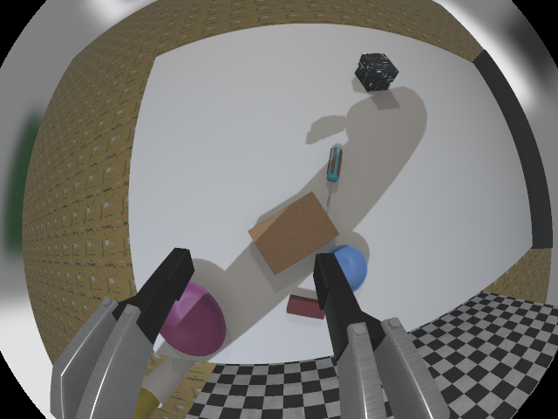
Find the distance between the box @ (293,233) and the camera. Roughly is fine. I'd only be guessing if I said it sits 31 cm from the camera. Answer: Around 29 cm
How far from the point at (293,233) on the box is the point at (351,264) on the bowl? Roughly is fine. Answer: Around 12 cm
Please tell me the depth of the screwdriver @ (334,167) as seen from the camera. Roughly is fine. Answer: Around 32 cm
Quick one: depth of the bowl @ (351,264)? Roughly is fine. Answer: Around 31 cm
